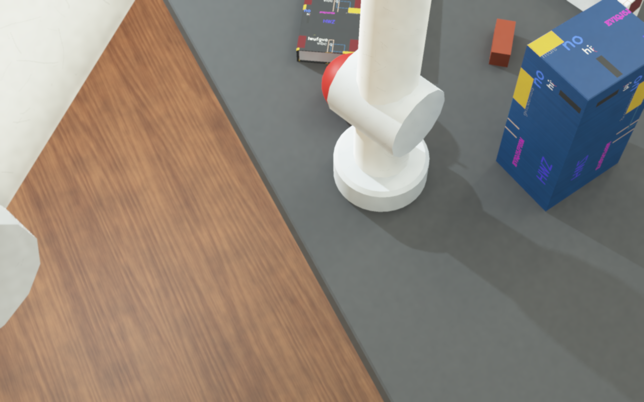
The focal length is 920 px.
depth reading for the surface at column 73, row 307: 1705 mm
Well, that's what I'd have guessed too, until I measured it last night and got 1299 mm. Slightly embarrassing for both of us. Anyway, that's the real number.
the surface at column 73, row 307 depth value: 1299 mm
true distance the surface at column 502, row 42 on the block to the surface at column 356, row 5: 126 mm
